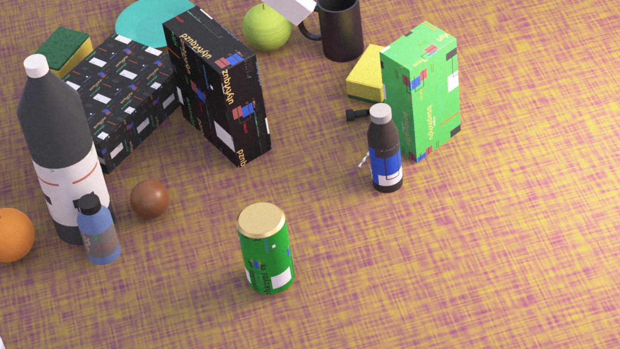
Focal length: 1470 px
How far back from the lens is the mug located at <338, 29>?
2.31 m

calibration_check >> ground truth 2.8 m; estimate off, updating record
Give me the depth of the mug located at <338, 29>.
2.8 m

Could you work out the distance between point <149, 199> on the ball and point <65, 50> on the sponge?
0.49 m

